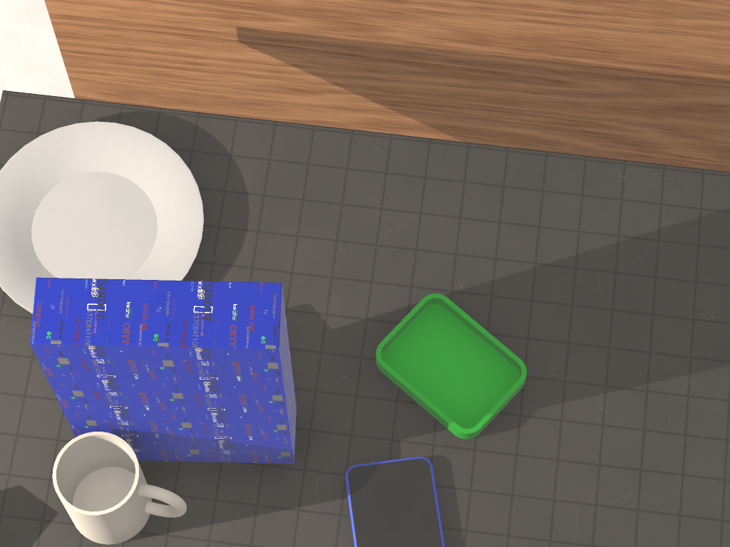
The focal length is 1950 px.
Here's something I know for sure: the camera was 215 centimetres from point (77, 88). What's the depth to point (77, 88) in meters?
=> 2.15 m.
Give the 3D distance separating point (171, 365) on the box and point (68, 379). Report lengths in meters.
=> Around 0.09 m.
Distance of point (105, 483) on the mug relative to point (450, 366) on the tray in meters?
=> Around 0.31 m.
